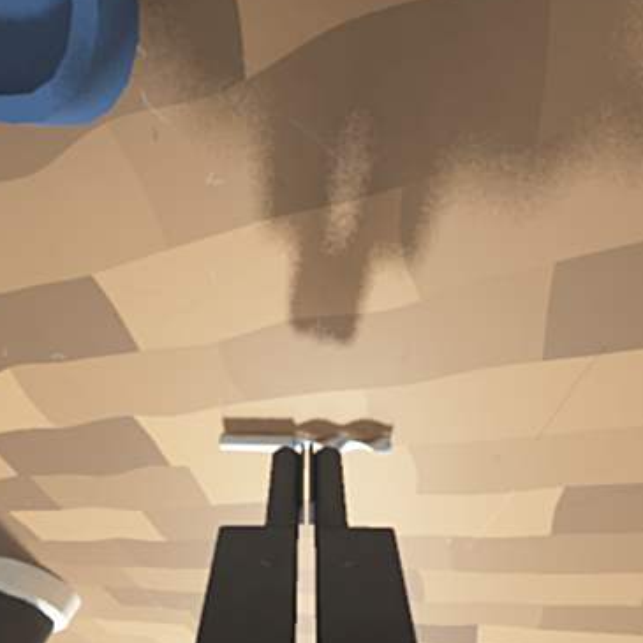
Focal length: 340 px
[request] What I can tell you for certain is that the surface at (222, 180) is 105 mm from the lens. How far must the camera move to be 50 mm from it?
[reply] 55 mm
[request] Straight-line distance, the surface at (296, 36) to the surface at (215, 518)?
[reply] 202 mm
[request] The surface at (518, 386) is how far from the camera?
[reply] 120 mm
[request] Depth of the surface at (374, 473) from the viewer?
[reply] 144 mm
